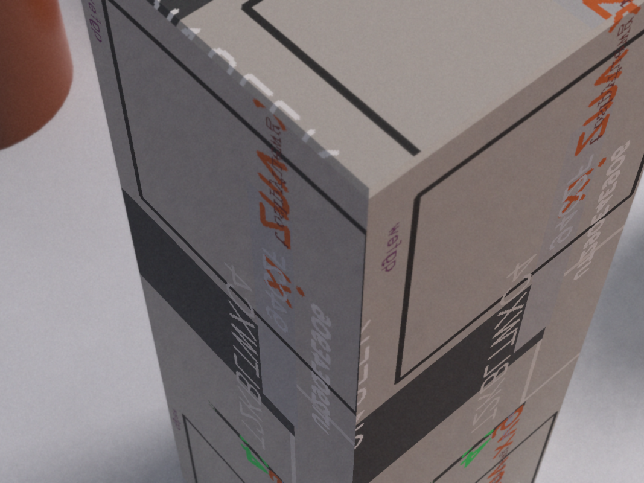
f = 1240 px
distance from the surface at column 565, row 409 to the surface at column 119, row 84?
Around 0.204 m, point to point.

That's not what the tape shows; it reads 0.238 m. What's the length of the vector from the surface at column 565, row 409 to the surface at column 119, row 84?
The answer is 0.238 m.

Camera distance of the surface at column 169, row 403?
The camera is 0.366 m from the surface at column 169, row 403.

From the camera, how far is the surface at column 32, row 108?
The camera is 0.487 m from the surface at column 32, row 108.

